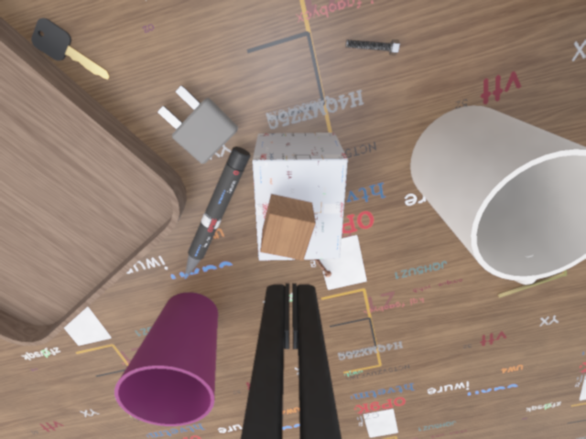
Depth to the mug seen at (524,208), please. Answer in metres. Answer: 0.275 metres
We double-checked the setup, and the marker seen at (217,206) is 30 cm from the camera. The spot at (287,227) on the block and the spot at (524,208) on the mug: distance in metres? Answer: 0.191 metres
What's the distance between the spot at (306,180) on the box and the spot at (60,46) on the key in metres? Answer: 0.2 metres
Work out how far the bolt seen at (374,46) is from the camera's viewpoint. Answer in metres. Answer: 0.251 metres
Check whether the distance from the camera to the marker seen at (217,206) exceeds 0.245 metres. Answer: yes
